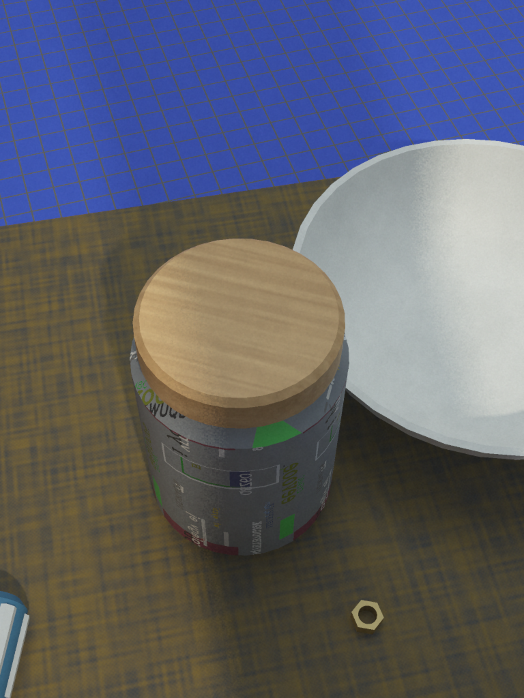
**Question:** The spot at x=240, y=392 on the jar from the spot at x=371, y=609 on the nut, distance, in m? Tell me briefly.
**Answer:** Somewhere around 0.112 m.

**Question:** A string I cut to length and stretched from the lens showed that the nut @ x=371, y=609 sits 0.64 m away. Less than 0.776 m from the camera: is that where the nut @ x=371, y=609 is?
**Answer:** yes

